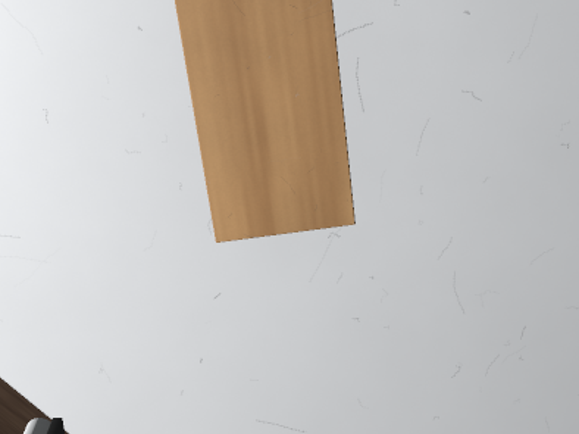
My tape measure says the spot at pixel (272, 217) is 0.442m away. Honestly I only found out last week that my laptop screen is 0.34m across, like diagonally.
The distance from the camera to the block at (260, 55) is 0.412m.
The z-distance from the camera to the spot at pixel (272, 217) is 0.442m.
